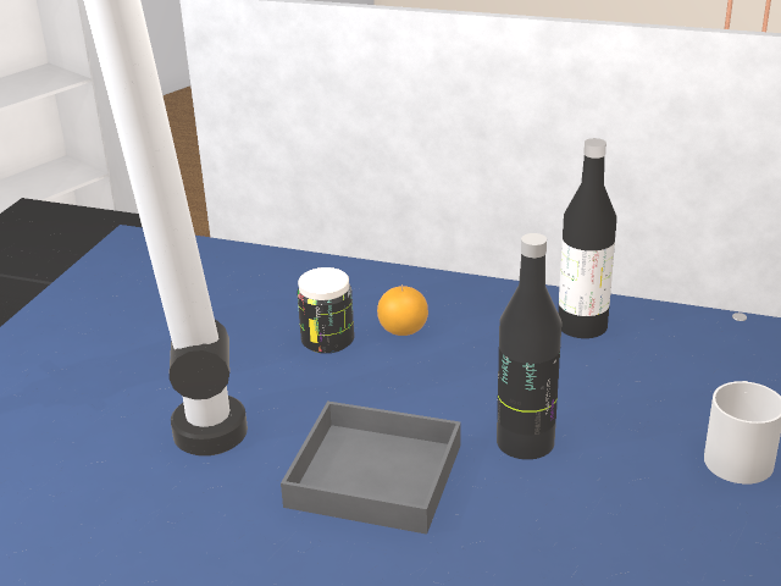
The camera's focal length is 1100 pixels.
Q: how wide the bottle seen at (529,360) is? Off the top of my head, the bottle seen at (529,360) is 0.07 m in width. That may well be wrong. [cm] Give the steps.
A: Depth ≈ 134.3 cm
Opposite edges: (500, 345), (559, 347)
Span in pixels = √((559 - 500)² + (347 - 345)²) = 59 px
Actual span = depth × span in pixels / focal length = 134.3 × 59 / 1100 = 7.2 cm
